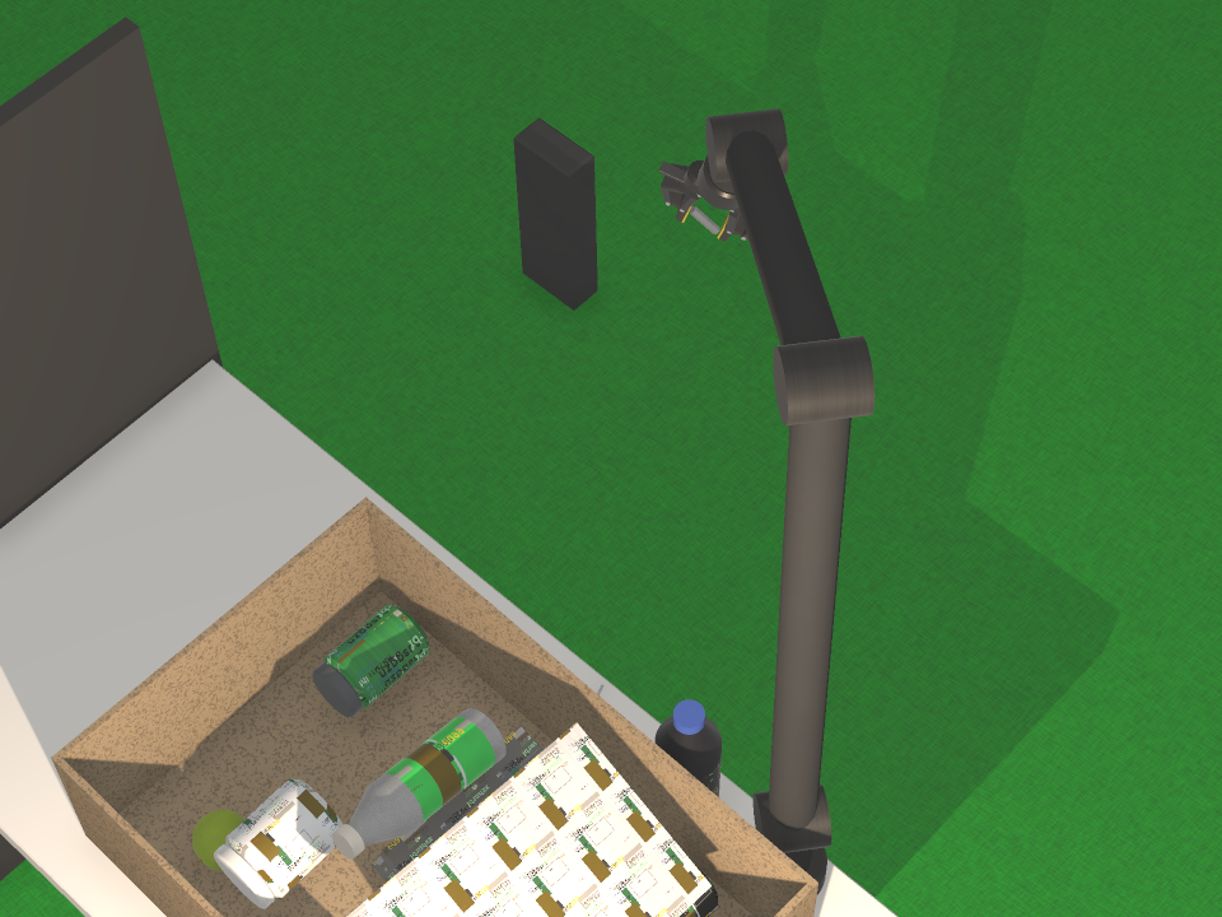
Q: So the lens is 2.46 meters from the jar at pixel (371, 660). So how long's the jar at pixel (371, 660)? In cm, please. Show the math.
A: Depth ≈ 246.0 cm, as given
Edges: (326, 699), (416, 621)
Apparent span = √((416 − 326)² + (699 − 621)²) = 119 px
Focal length ≈ 2440 px
Physical span = depth × apparent span ÷ focal length = 246.0 × 119 ÷ 2440 = 12.0 cm
